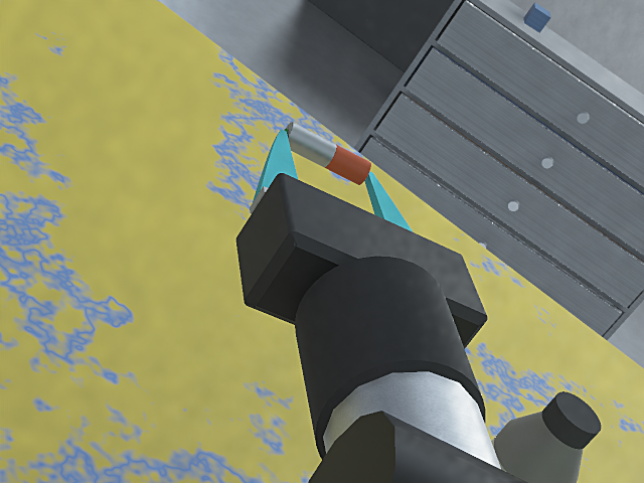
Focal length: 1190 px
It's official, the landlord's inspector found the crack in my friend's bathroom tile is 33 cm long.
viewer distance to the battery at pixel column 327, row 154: 63.9 cm
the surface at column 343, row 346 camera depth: 46.2 cm
